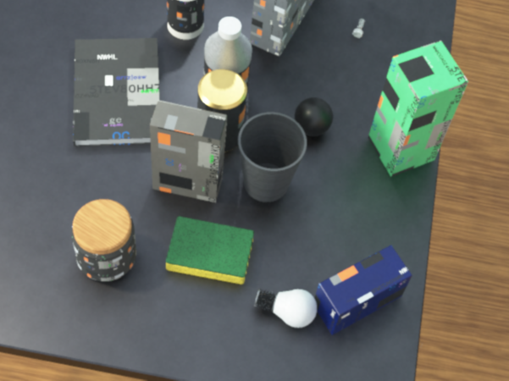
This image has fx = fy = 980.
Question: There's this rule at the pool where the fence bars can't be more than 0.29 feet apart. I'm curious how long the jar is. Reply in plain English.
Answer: Roughly 0.4 feet.

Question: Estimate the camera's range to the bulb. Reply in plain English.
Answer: The camera is 4.1 feet from the bulb.

